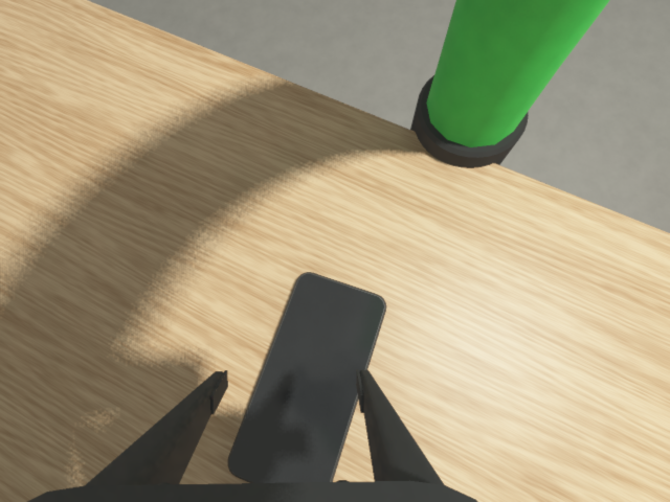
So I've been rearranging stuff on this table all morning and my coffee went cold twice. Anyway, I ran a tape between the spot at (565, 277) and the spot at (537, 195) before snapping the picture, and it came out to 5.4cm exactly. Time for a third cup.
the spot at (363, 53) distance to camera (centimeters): 103.4
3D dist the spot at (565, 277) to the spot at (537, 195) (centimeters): 5.4
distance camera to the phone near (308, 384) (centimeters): 20.4
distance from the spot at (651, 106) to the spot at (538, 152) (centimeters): 32.4
